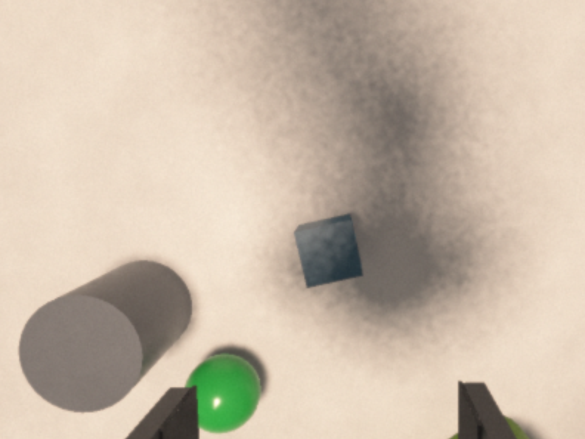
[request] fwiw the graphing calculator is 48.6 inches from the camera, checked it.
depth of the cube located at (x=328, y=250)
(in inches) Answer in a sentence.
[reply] Seen from the camera, the cube located at (x=328, y=250) lies at a depth of 10.2 inches.
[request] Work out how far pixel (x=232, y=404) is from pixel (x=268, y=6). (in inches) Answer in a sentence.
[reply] The vector from pixel (x=232, y=404) to pixel (x=268, y=6) has a length of 8 inches.
